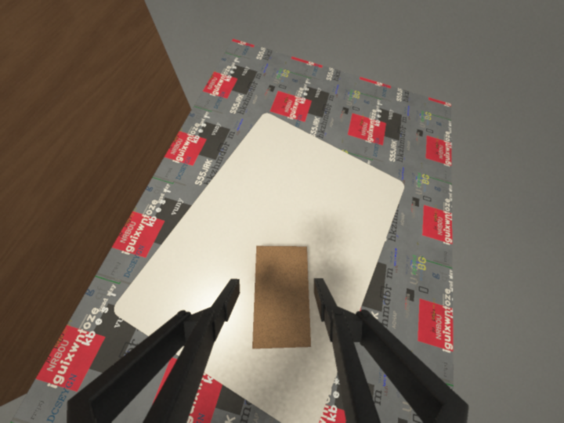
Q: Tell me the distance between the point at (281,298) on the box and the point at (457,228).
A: 1.29 meters
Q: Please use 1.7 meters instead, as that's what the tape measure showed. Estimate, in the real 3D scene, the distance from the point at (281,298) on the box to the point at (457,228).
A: 1.7 meters
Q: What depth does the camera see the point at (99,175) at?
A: 0.659 meters
